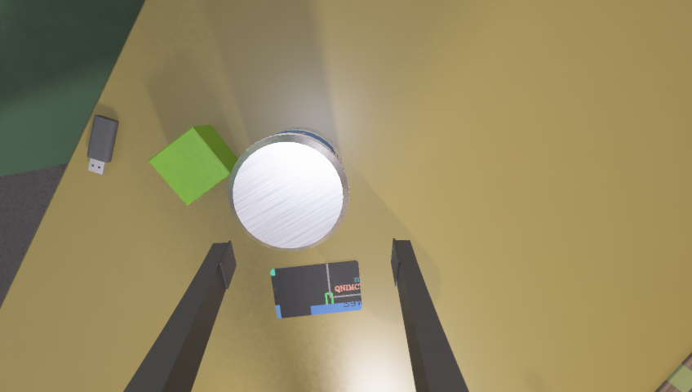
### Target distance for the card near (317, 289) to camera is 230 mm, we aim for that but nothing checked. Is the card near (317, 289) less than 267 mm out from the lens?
No

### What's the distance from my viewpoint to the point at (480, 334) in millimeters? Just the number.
369

